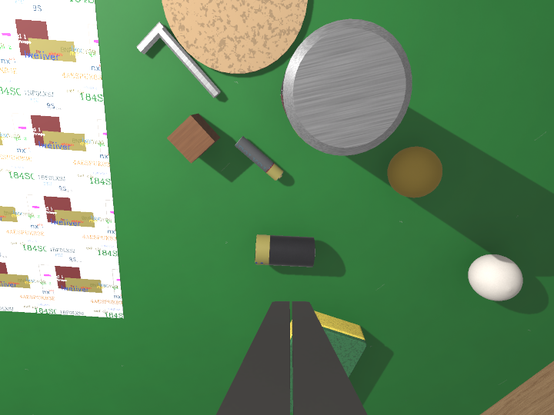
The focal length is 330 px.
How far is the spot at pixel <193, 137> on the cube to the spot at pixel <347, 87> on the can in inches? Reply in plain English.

The distance is about 5.7 inches.

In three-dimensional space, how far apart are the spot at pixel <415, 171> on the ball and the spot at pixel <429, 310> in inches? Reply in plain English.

Close to 6.3 inches.

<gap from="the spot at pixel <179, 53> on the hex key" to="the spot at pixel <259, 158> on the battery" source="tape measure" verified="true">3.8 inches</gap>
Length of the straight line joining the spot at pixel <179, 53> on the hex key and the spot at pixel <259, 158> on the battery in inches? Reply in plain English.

Straight line: 3.8 inches.

